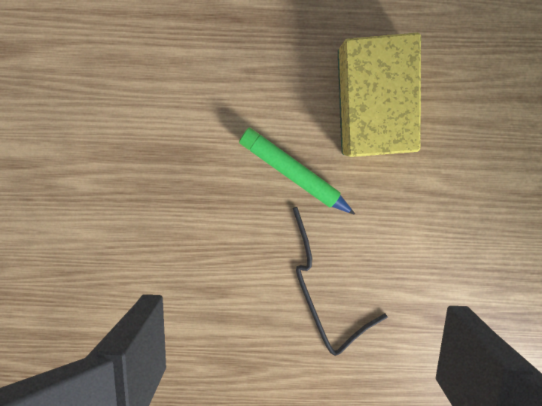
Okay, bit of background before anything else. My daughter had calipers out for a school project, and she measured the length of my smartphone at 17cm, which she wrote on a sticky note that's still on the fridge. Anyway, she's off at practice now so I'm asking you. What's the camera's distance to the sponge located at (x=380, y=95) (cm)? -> 27.2
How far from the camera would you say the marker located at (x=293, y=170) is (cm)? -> 29.8
